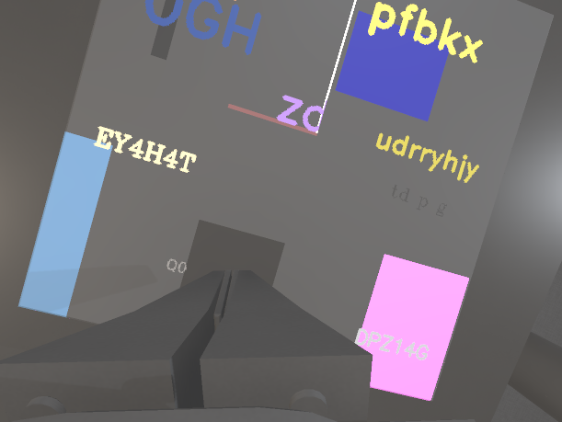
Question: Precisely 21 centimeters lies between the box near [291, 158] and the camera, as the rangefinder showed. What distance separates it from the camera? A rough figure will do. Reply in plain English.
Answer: The depth of the box near [291, 158] is 21 centimeters.

